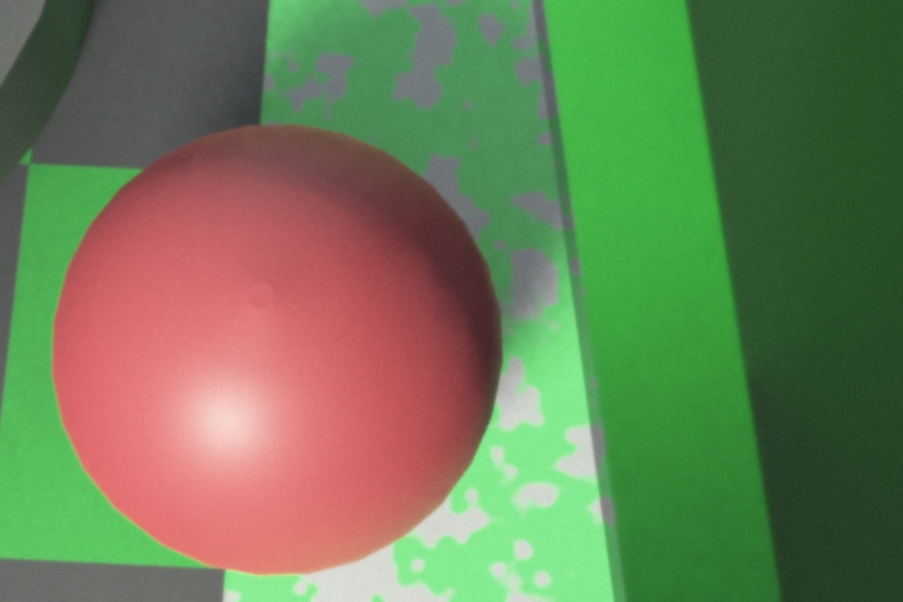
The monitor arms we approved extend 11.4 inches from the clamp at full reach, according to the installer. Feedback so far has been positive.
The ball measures 2.1 inches across.
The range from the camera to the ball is 7.9 inches.
